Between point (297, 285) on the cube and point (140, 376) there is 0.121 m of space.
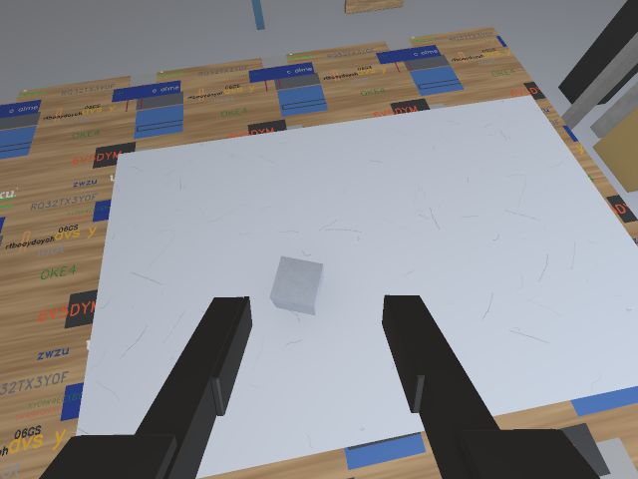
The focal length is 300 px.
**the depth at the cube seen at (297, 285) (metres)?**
That's 0.19 m.

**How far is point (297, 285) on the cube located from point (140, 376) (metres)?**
That's given as 0.121 m.

